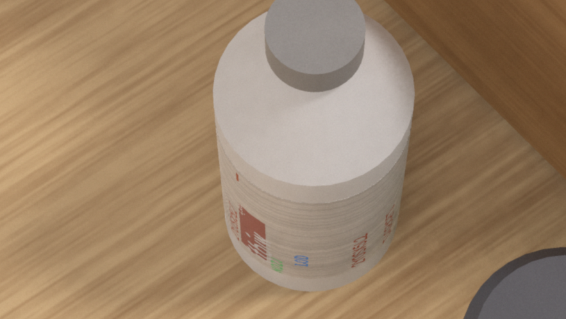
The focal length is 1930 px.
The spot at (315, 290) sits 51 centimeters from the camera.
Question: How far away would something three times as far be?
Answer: 153 centimeters

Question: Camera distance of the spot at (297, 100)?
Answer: about 43 centimeters

